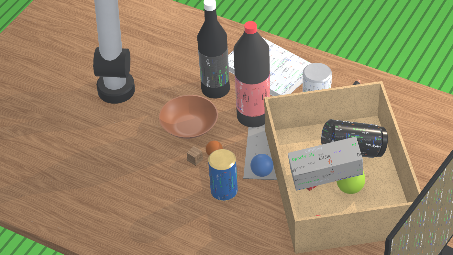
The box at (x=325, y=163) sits 8.7 feet from the camera.
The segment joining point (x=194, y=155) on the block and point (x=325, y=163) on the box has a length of 1.2 feet.
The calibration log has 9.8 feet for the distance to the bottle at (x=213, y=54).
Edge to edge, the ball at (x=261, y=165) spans 0.2 feet.
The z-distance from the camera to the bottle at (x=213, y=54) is 9.8 feet.
